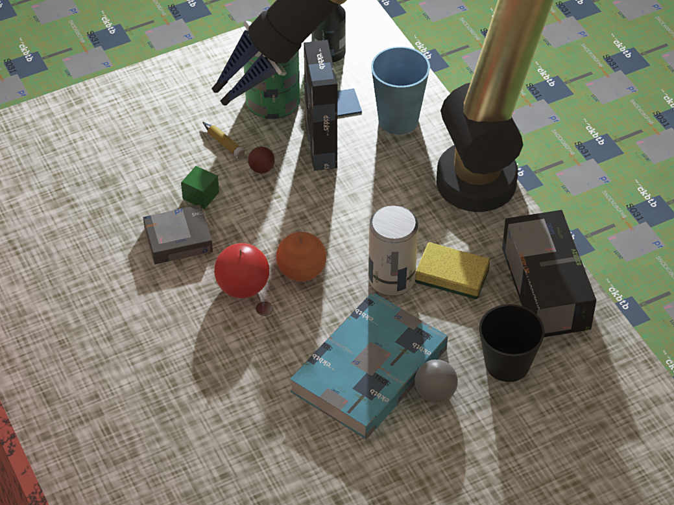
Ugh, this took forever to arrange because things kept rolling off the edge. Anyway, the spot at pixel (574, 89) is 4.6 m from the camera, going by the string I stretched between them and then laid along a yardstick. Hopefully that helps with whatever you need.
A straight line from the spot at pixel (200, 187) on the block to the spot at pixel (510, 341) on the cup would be 0.64 m long.
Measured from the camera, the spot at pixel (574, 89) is 4.6 m away.
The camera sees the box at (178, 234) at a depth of 3.07 m.
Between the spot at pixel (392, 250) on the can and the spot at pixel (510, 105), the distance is 0.34 m.
